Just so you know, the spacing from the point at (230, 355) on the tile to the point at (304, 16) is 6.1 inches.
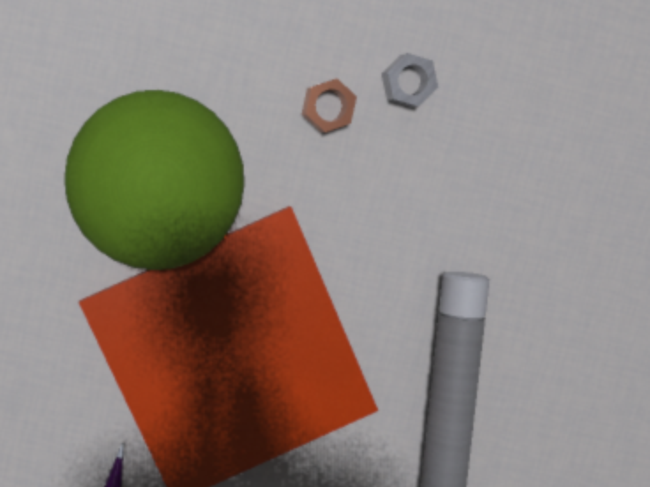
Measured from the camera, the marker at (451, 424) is 16.2 inches away.
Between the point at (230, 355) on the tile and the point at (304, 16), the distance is 6.1 inches.
